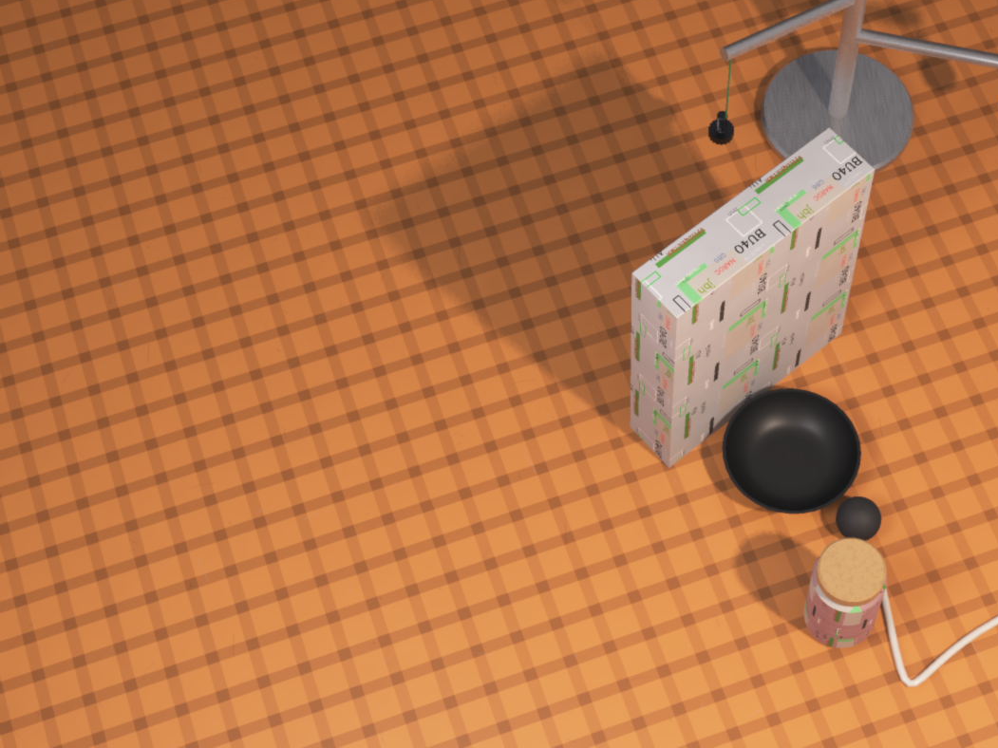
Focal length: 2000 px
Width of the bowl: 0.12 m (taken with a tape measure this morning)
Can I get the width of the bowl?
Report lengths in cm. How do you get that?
True size = 12.0 cm (as stated)
There's nothing to calculate: the width is 12.0 cm.
